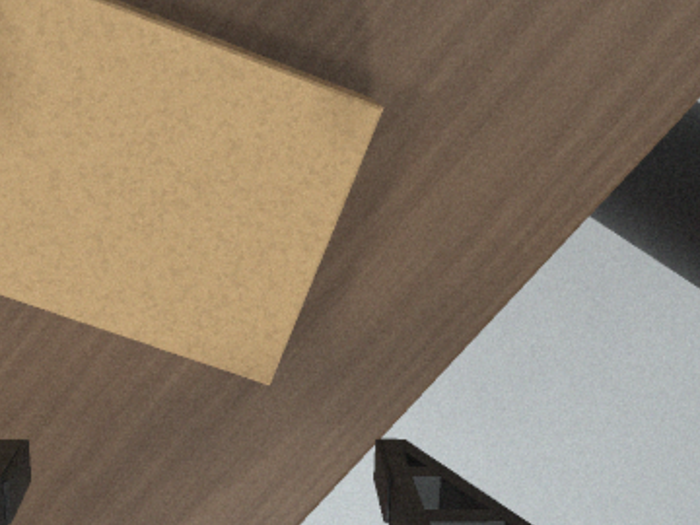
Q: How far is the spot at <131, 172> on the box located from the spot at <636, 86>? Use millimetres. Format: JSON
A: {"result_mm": 129}
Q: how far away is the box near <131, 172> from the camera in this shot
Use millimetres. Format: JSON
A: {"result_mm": 193}
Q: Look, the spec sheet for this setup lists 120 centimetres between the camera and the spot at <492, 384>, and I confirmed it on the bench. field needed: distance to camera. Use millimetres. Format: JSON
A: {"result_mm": 1200}
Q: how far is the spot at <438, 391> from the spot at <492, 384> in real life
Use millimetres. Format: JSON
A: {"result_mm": 76}
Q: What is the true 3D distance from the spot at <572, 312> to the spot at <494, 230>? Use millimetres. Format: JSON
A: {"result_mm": 986}
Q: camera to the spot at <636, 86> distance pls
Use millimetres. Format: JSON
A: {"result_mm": 224}
